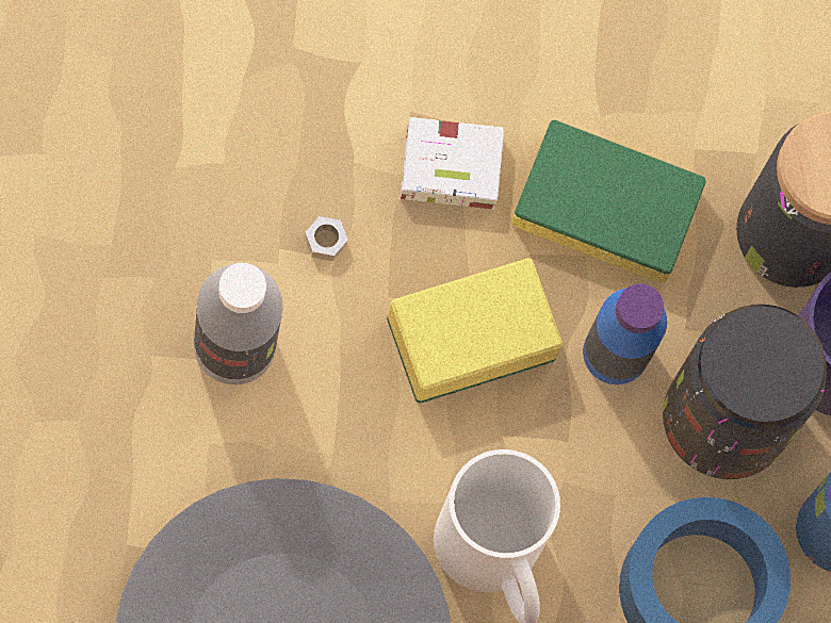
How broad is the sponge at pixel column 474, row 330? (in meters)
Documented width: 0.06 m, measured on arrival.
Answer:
0.06 m
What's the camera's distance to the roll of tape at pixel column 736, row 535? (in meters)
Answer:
about 1.97 m
